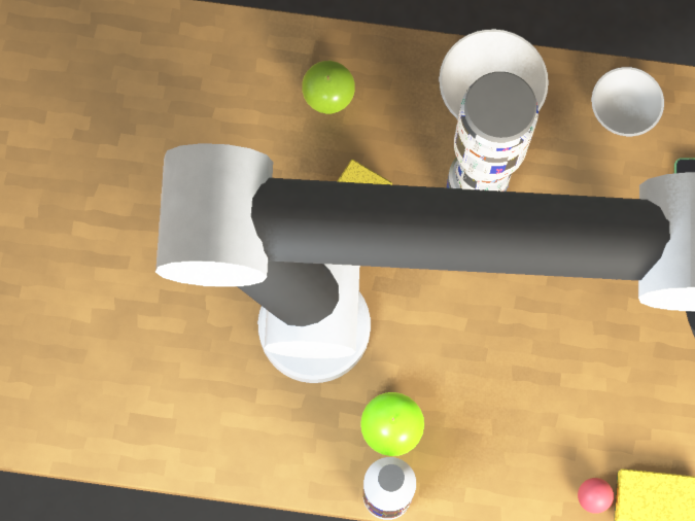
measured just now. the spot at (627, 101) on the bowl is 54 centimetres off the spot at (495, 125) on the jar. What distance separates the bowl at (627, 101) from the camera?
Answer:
Around 277 centimetres
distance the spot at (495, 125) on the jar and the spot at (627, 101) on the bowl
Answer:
54 centimetres
